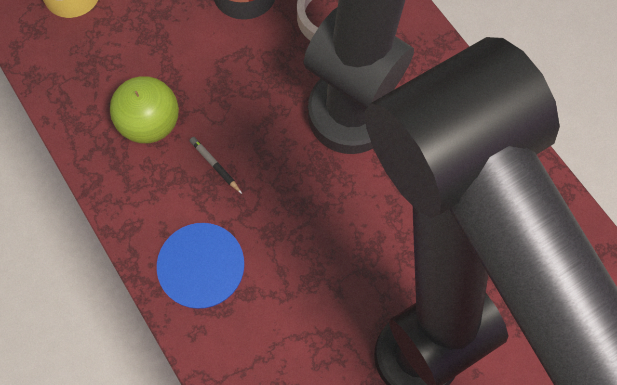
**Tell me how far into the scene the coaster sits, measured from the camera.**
The distance from the camera to the coaster is 847 mm.

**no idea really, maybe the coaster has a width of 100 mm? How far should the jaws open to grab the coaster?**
The coaster measures 103 mm across.

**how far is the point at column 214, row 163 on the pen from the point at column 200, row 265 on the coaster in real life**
Measured point to point, the point at column 200, row 265 on the coaster and the point at column 214, row 163 on the pen are 129 mm apart.

